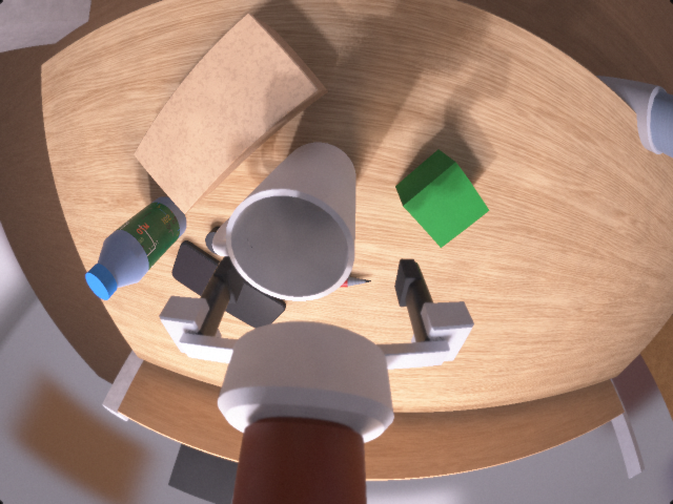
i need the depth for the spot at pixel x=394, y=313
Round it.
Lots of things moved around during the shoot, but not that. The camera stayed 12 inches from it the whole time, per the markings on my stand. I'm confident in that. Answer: That's 12 inches.
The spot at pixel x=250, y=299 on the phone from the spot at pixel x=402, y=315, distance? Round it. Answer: 7 inches
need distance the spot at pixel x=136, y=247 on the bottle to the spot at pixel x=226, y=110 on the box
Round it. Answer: It comes to 6 inches.
